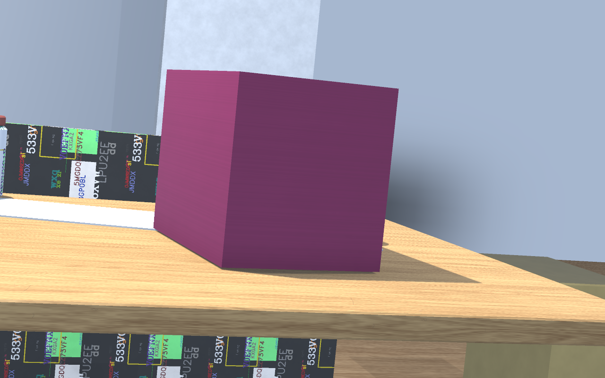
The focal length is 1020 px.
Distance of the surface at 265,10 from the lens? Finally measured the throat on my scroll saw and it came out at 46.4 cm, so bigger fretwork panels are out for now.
The depth of the surface at 265,10 is 479 cm.
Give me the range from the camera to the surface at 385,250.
The scene depth at the surface at 385,250 is 144 cm.
